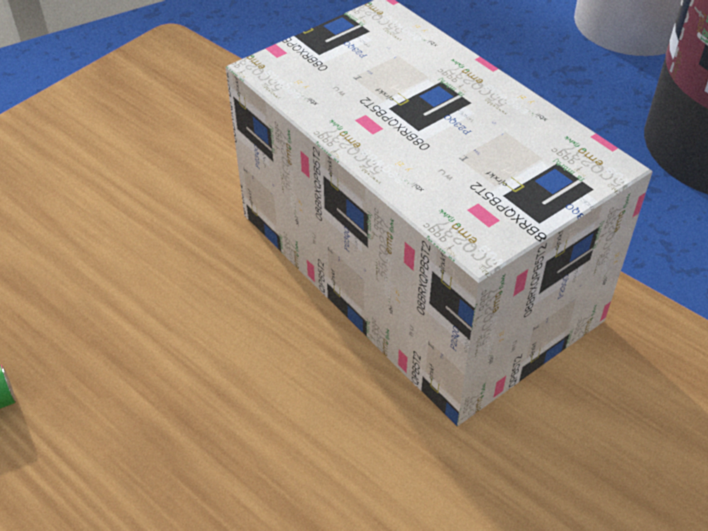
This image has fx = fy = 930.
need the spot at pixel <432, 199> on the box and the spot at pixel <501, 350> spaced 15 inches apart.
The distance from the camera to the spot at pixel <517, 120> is 12 inches.
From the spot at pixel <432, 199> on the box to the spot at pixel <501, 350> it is 2 inches.
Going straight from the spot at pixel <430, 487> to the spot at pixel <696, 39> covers 8 inches.
